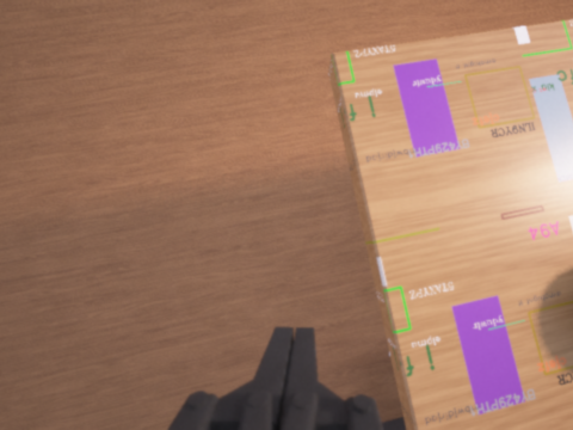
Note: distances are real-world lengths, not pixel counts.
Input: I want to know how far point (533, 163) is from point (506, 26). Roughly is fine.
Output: 127 cm
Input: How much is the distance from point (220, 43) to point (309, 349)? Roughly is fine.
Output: 121 cm
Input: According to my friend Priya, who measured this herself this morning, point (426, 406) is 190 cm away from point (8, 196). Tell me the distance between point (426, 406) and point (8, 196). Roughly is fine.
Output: 190 cm
